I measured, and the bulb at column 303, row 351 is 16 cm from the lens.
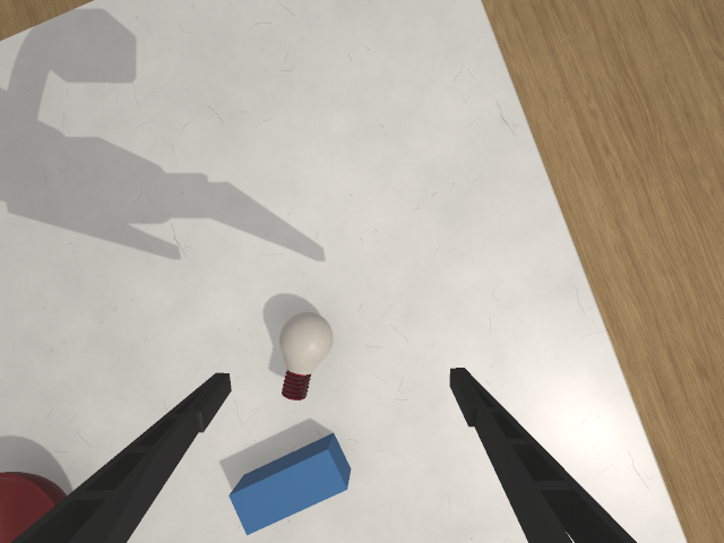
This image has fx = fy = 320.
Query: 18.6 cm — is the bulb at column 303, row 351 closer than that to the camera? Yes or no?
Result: yes
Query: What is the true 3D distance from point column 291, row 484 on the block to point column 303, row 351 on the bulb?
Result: I get 7.3 cm.
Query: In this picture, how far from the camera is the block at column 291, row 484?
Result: 16.9 cm from the camera.
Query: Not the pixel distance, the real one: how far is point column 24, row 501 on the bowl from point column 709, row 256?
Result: I get 129.4 cm.
